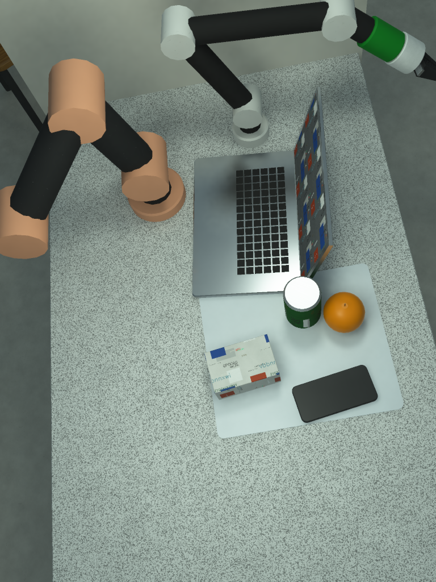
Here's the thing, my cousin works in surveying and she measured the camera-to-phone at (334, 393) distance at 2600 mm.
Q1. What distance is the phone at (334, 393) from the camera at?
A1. 2600 mm.

